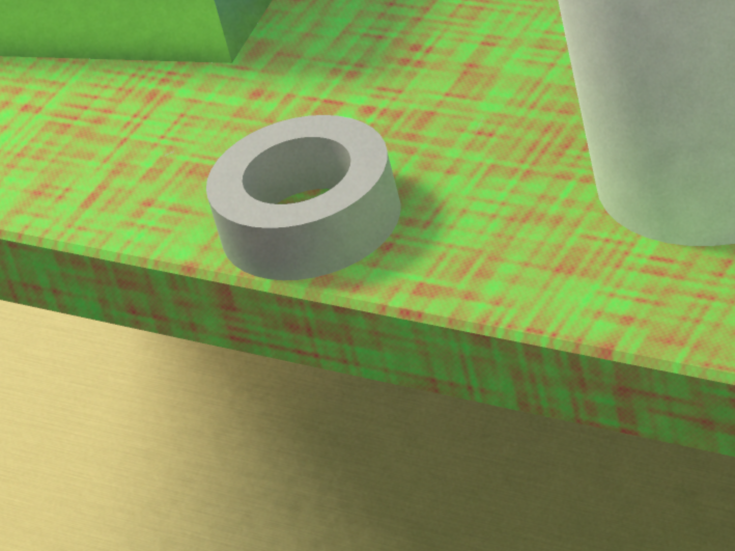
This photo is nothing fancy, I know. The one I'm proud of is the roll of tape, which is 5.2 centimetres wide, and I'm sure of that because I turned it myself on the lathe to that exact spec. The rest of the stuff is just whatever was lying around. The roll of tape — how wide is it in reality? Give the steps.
True span = 5.2 cm (from the question)
There's nothing to calculate: the width is 5.2 cm.
